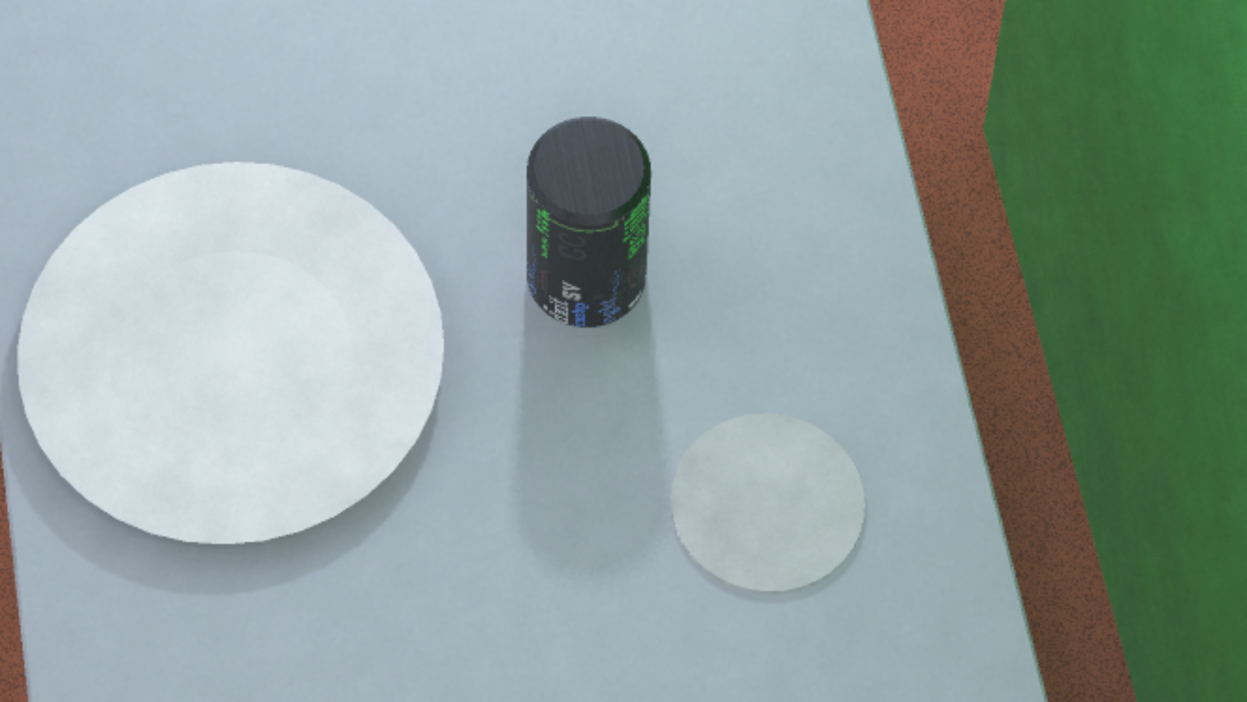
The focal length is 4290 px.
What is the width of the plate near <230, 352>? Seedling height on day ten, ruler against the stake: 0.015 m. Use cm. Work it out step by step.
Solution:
Depth: about 232.1 cm
Edge pixels: (17, 352), (442, 352)
Size in the image = 442 - 17 = 425 px
Actual size = depth * size in the image / focal length = 232.1 * 425 / 4290 = 23.0 cm
